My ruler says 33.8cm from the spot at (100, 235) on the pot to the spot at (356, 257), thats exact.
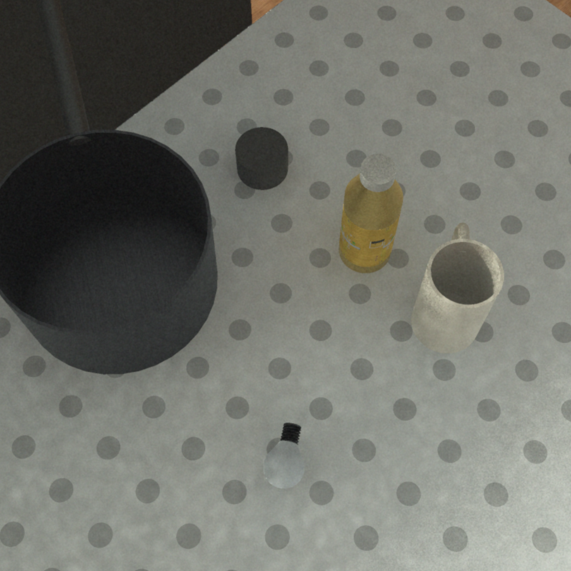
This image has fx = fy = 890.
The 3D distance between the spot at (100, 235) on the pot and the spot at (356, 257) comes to 33.8cm.
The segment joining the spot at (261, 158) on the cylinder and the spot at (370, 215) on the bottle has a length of 21.7cm.
